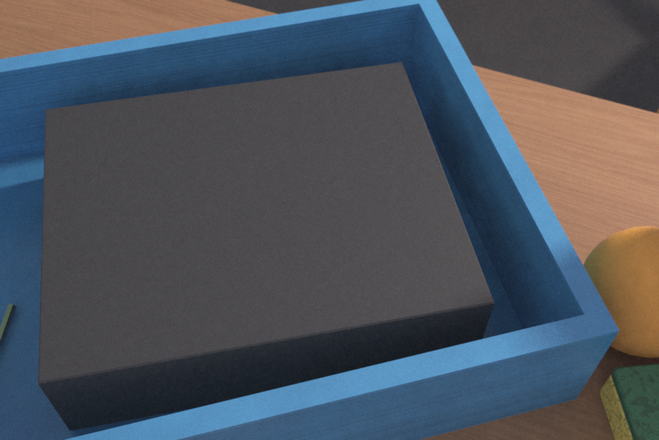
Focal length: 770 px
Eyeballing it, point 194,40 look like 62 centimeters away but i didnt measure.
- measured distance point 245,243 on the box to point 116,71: 15.6 centimeters
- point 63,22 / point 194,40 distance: 18.1 centimeters
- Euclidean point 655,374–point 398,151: 17.8 centimeters
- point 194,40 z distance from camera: 47.1 centimeters
